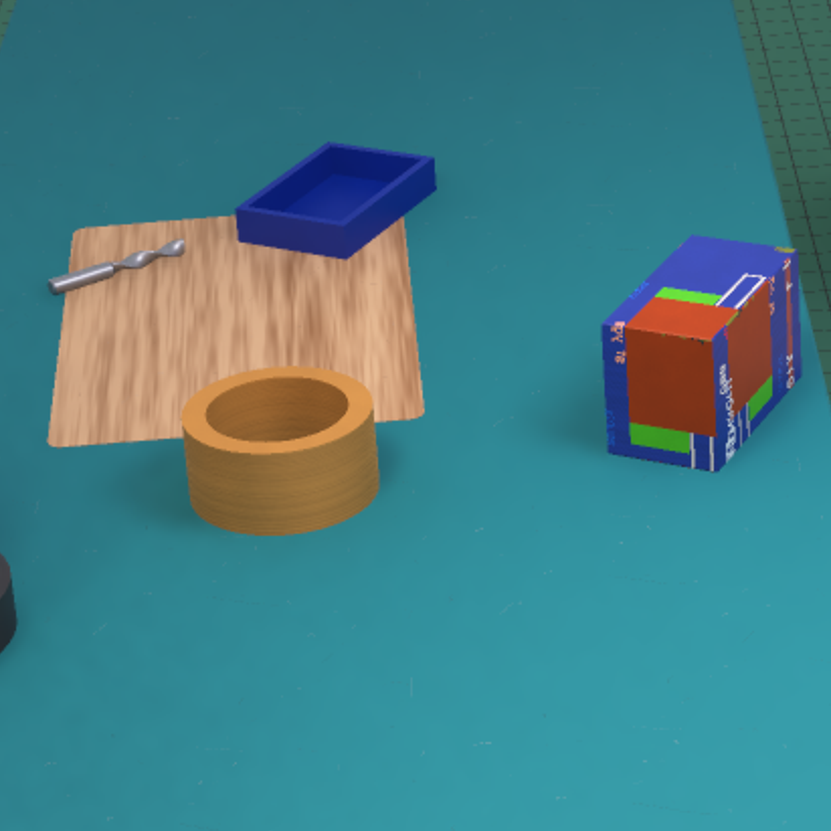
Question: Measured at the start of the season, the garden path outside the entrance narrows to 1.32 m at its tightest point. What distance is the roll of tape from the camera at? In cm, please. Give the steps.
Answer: Real span ≈ 9.8 cm
Edge pixels: (187, 459), (374, 442)
Apparent span = √((374 - 187)² + (459 - 442)²) = 188 px
Focal length ≈ 3350 px
Distance = focal length · real span / apparent span = 3350 · 9.8 / 188 = 174.6 cm
